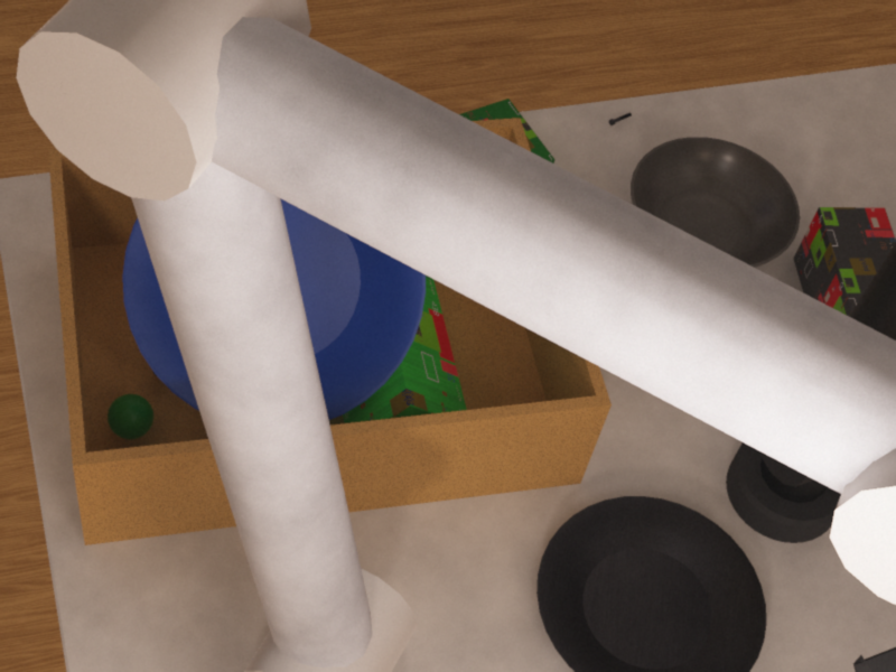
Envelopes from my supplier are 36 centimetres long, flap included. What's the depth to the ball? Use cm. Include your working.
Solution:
True size ≈ 3.5 cm
Edges: (108, 416), (152, 416)
Apparent size = 152 - 108 = 44 px
Focal length ≈ 1490 px
Depth = focal length × true size / apparent size = 1490 × 3.5 / 44 = 118.5 cm
